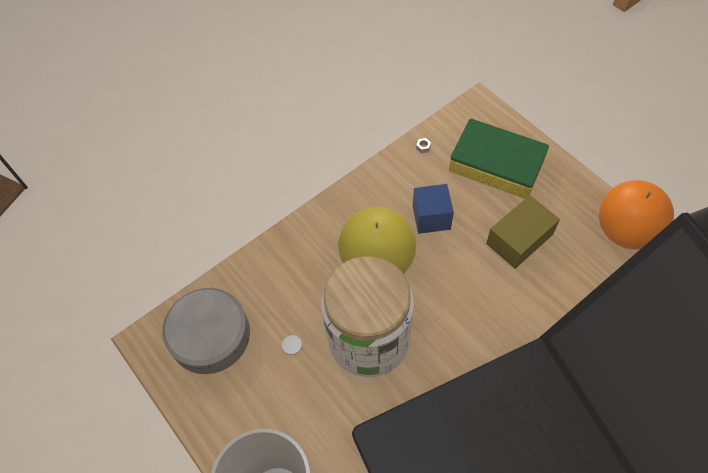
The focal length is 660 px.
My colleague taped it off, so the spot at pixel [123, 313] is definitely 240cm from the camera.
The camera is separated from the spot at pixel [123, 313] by 240cm.
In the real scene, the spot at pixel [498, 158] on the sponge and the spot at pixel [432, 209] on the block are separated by 15.1cm, point to point.
